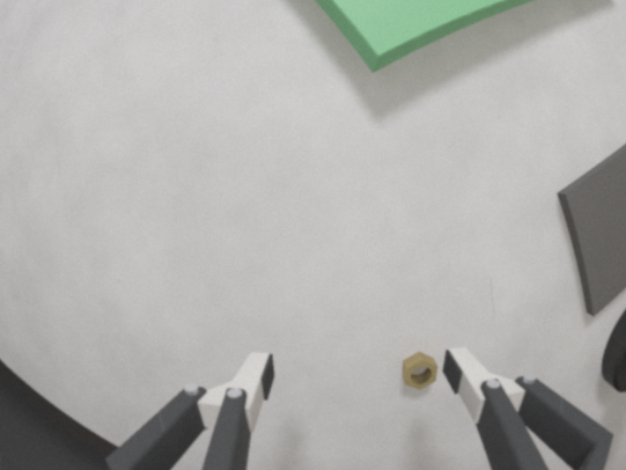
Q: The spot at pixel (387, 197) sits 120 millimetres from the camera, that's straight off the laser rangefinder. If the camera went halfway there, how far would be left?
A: 60 millimetres
